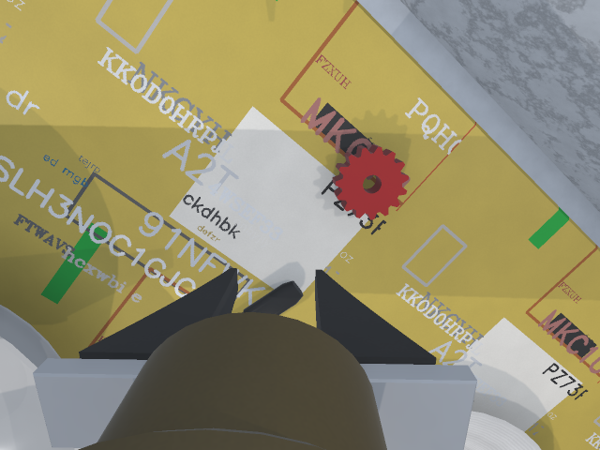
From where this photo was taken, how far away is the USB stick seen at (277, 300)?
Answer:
22 centimetres
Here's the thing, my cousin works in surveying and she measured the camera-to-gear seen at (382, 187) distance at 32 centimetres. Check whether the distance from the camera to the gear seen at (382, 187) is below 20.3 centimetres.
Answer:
no
